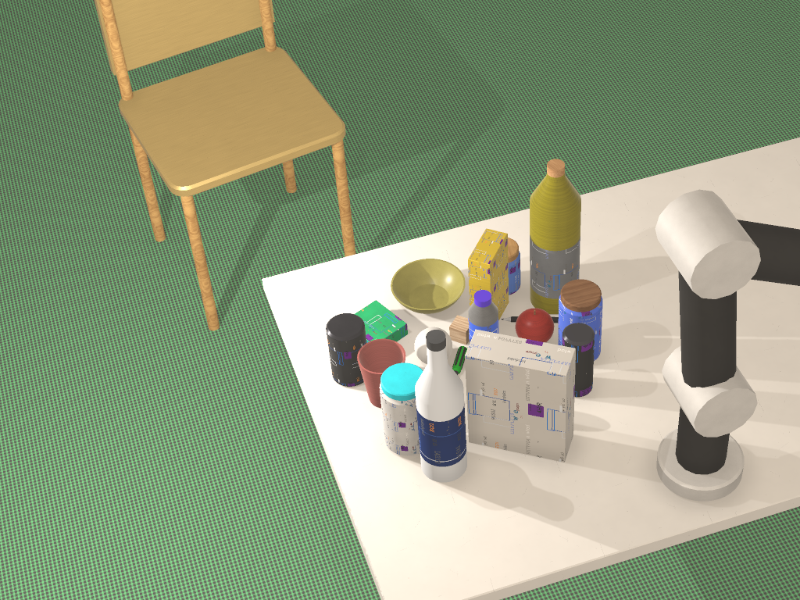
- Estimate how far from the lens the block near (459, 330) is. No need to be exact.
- 9 feet
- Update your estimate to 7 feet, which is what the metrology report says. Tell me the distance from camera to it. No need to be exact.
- 7 feet
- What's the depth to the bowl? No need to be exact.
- 7 feet
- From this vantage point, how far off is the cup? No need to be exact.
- 7 feet
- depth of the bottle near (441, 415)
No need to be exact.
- 6 feet
